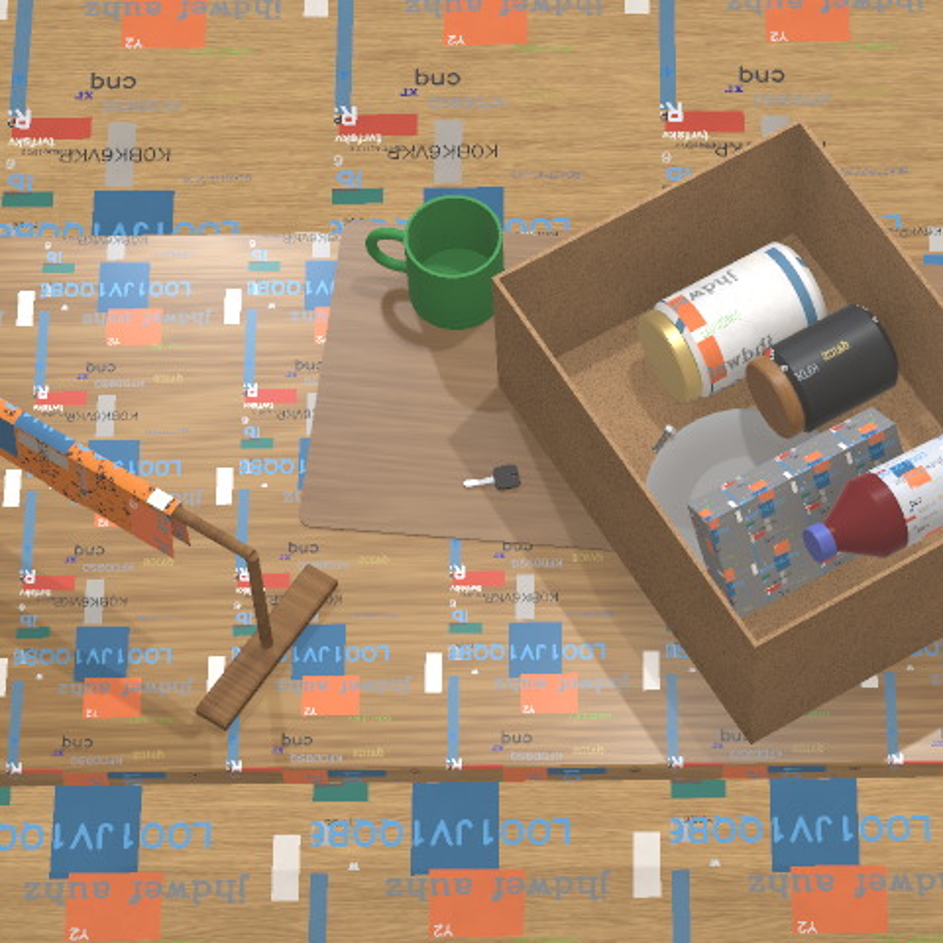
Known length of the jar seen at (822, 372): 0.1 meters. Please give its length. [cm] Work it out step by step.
Physical span: about 10.0 cm (as stated)
No estimate is needed, so the answer is 10.0 cm.
